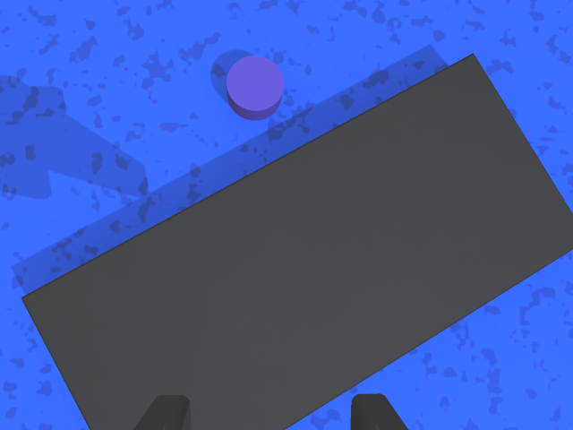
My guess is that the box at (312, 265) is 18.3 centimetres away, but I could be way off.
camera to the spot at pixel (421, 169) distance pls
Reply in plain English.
22 centimetres.
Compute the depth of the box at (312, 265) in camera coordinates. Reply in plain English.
Around 21.1 centimetres.
